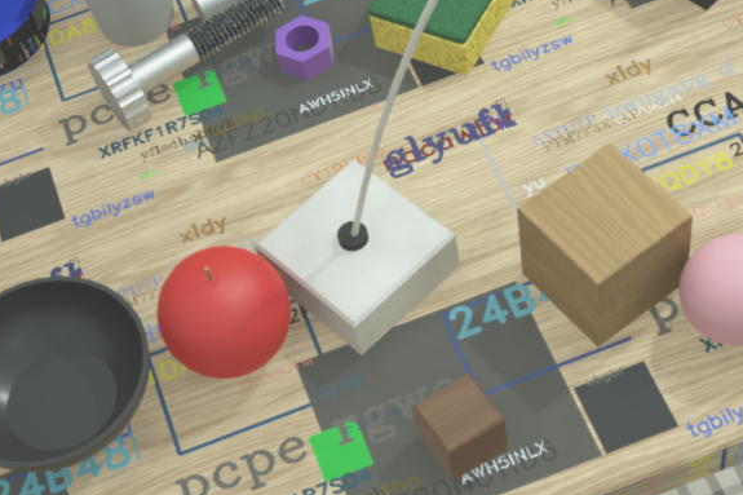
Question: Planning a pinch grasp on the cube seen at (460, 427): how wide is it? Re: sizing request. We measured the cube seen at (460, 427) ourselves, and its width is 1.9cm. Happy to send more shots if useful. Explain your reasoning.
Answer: Actual size = 1.9 cm (given)
There's nothing to calculate: the width is 1.9 cm.
